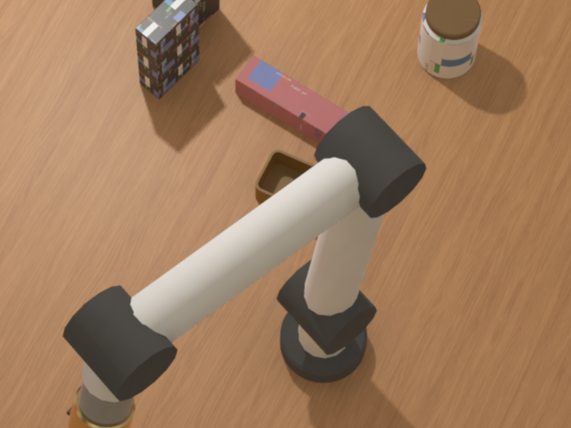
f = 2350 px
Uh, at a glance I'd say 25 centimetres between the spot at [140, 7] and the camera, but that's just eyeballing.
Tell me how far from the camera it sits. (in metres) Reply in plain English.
The spot at [140, 7] sits about 3.4 m away.
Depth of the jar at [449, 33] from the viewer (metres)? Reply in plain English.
The camera is 3.24 m from the jar at [449, 33].
